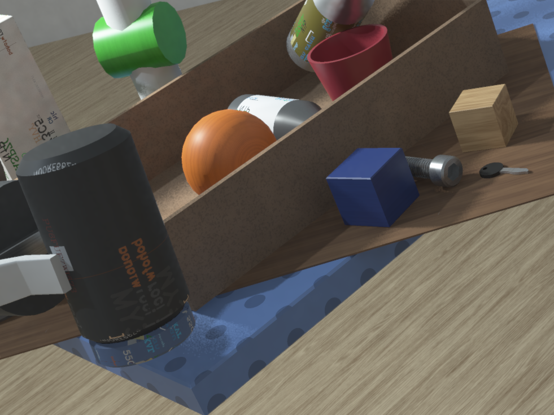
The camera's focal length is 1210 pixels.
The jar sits 63.7 cm from the camera.
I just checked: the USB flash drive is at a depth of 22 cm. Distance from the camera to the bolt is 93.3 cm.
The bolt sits 93.3 cm from the camera.
